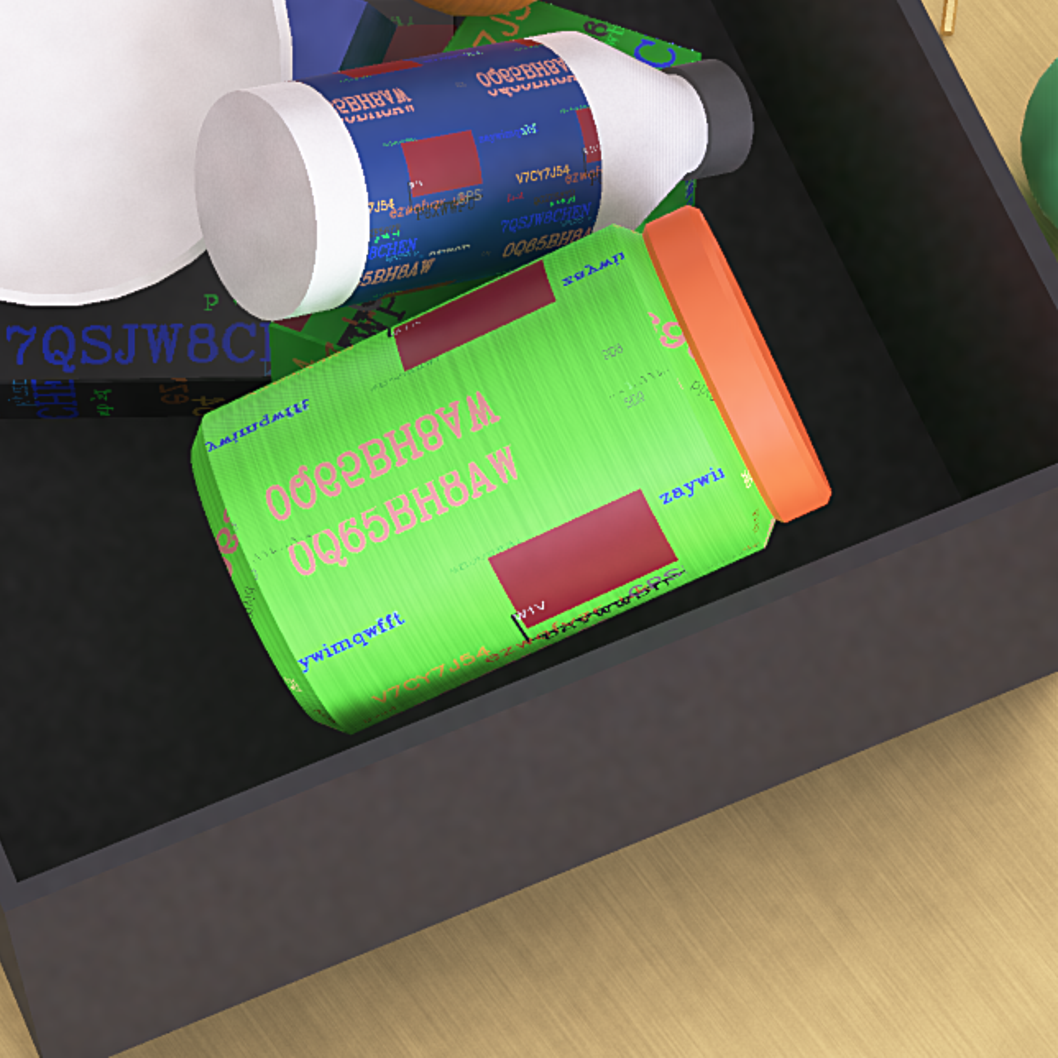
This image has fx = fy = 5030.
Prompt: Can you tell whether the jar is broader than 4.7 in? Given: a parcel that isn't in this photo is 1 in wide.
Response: No

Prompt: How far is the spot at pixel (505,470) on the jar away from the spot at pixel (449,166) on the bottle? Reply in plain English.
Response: Approximately 3.5 in.

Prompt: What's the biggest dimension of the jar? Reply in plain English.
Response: I'd put the jar at 5.4 in.

